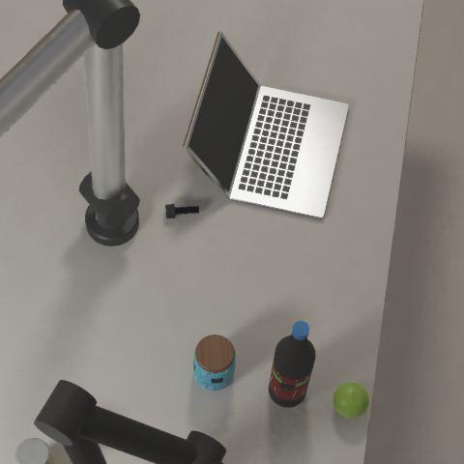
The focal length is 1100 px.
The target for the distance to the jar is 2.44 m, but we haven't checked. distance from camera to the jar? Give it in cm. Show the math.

True size ≈ 11.6 cm
Edge pixels: (214, 334), (214, 390)
Size in the image = 390 − 334 = 56 px
Distance from the camera = focal length × true size ÷ size in the image = 1100 × 11.6 ÷ 56 = 227.9 cm
